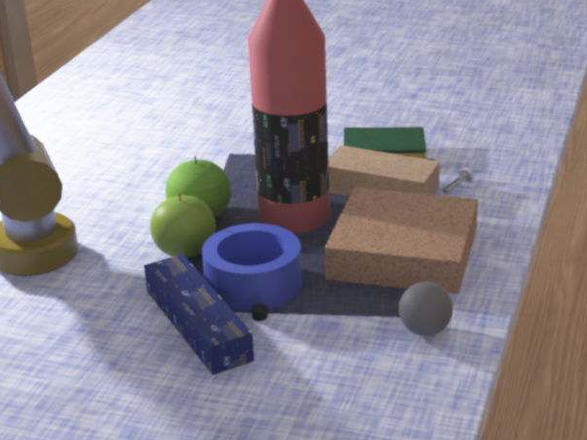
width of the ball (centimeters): 5.5
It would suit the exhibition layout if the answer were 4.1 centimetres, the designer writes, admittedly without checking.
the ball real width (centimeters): 5.5
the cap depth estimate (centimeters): 124.2
